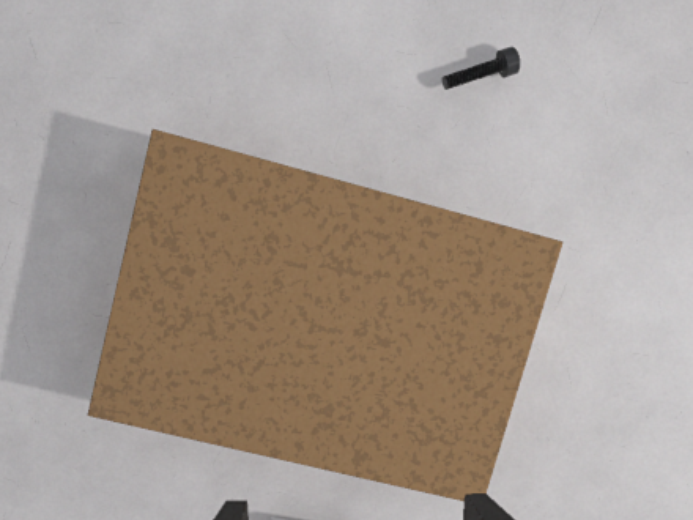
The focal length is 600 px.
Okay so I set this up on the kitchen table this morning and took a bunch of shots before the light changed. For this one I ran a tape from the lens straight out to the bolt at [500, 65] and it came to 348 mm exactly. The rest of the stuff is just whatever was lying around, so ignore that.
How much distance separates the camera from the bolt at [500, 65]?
348 mm
